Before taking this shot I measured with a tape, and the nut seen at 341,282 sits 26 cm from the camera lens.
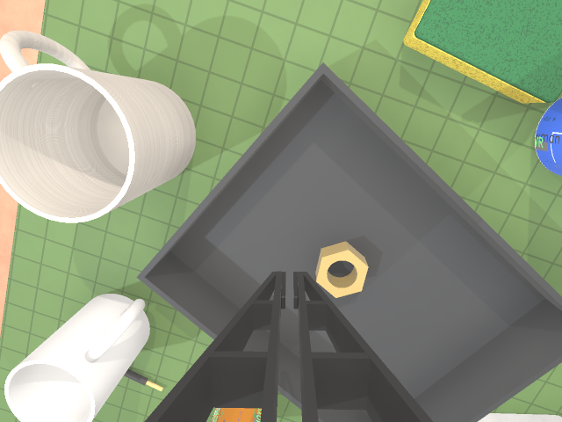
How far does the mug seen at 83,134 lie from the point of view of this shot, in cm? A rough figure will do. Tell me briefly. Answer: That's 24 cm.
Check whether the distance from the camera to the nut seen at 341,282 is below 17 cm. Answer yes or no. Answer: No.
